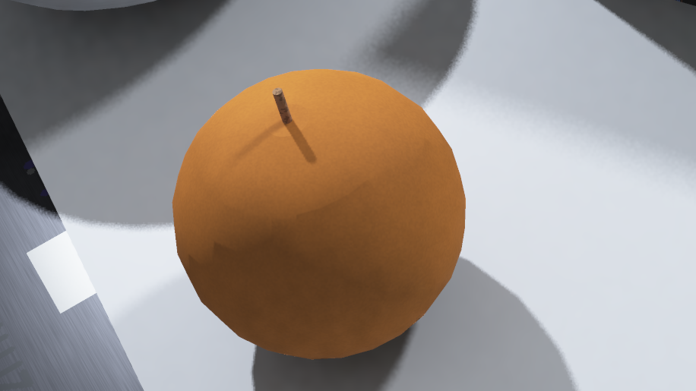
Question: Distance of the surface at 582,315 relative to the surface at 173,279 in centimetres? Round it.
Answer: 12cm

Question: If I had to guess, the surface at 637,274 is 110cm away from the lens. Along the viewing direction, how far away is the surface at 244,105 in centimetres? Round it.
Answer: 36cm

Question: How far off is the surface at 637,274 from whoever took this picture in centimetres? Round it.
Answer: 38cm

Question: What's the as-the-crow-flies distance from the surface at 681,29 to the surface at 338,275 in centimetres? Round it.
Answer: 17cm

